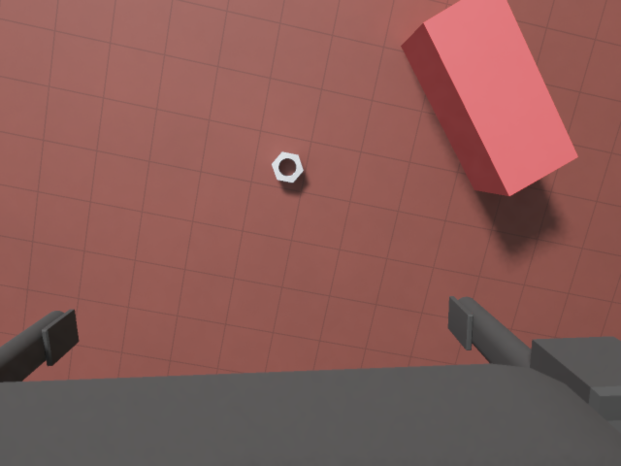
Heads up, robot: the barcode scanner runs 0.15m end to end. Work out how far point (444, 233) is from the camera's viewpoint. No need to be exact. Point (444, 233) has a depth from the camera of 0.27m.
